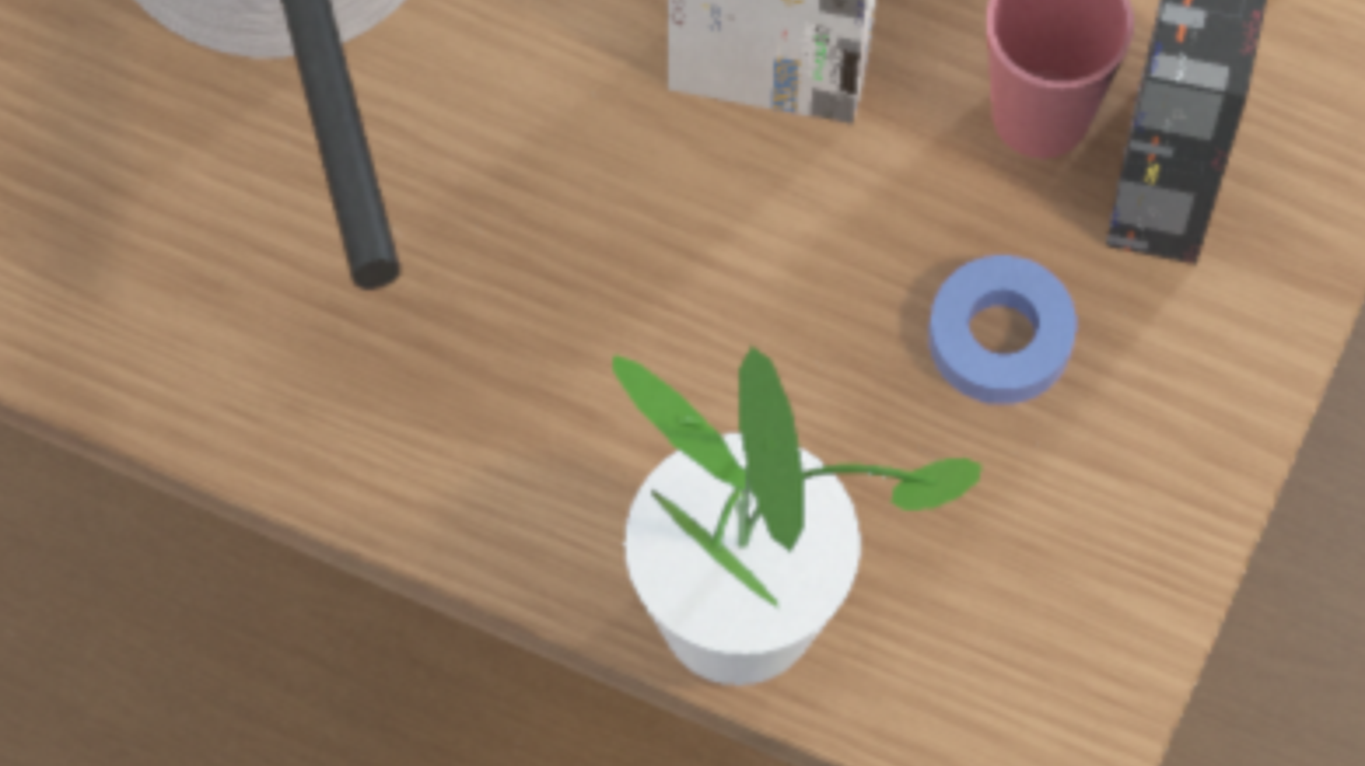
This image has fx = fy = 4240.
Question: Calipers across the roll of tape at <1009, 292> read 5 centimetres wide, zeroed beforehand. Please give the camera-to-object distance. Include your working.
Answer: Actual span ~ 5.0 cm, as given
Edge pixels: (932, 330), (1072, 330)
Span in pixels = 1072 - 932 = 140 px
Distance = focal length * actual span / span in pixels = 4240 * 5.0 / 140 = 151.4 cm
